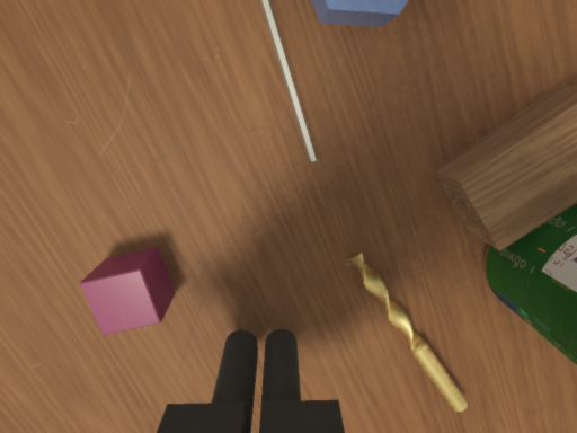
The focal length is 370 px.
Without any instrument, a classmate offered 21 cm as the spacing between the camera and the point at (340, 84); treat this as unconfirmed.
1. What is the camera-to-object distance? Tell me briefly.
13.9 cm, roughly.
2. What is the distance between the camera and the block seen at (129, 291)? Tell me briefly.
Roughly 13.5 cm.
